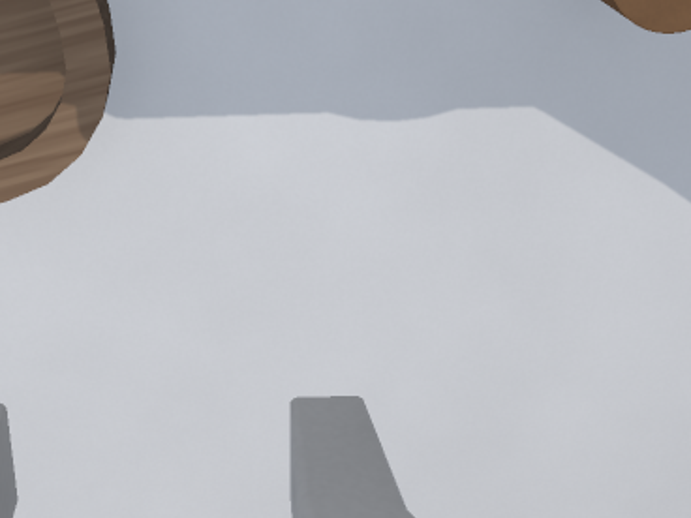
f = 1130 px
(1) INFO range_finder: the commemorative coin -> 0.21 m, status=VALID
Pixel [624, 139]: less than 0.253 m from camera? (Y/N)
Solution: Y
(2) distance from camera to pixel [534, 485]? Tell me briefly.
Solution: The camera is 0.251 m from pixel [534, 485].
